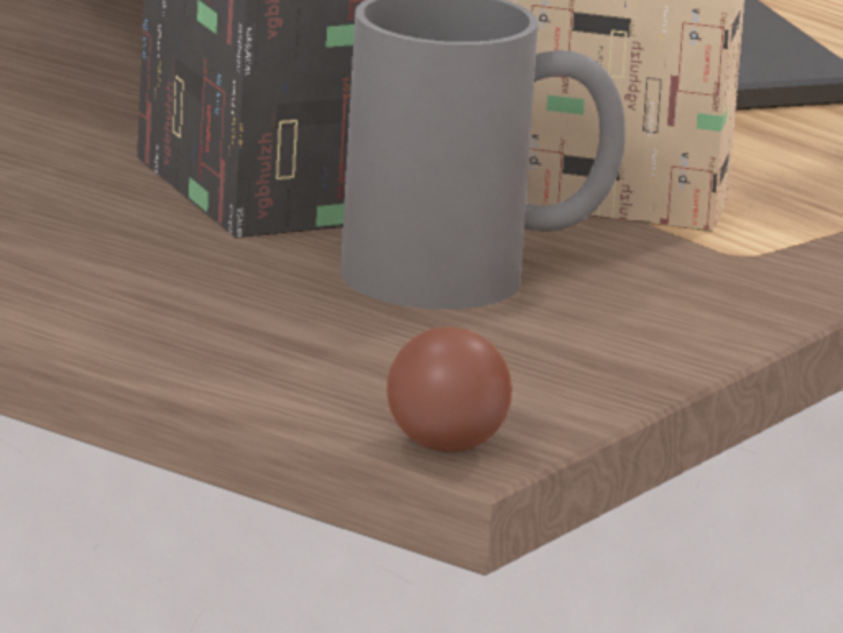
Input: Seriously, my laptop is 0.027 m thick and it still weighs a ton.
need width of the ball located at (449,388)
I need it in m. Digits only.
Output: 0.04
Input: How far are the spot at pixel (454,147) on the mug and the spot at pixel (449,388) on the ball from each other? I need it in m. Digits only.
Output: 0.16
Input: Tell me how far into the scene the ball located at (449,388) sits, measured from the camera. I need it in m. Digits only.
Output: 1.84
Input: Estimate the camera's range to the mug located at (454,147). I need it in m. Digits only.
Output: 1.98
